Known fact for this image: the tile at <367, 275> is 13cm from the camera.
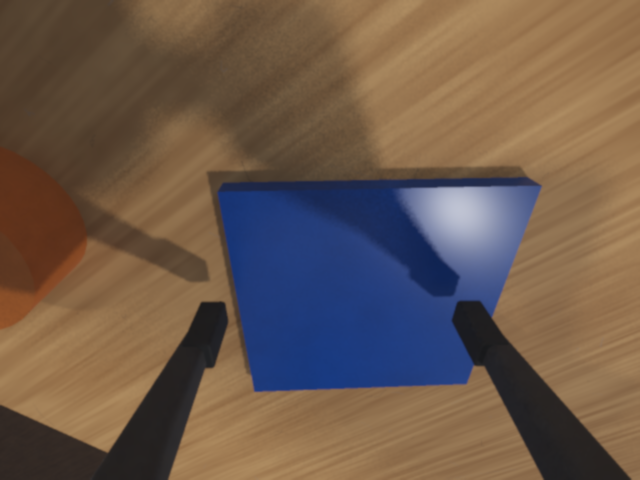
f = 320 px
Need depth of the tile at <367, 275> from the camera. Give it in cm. 13cm
